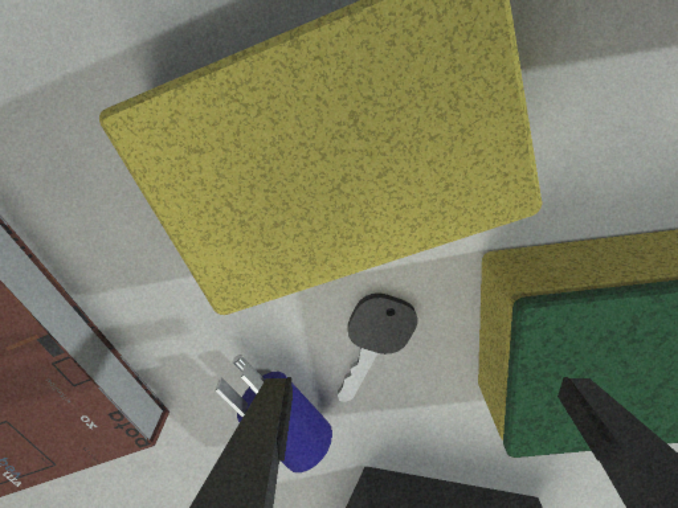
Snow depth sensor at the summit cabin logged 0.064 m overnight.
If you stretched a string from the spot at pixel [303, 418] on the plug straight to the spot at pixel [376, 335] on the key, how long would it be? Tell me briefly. 0.046 m
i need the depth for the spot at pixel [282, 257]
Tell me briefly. Around 0.126 m.
